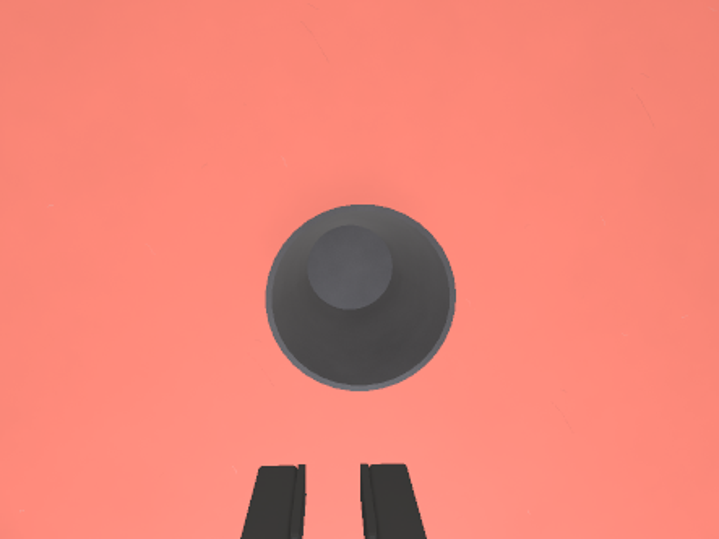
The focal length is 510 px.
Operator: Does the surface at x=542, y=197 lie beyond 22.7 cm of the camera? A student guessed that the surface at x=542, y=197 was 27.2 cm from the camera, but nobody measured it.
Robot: yes
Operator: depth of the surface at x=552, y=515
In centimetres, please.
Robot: I'd say 38.8 cm.
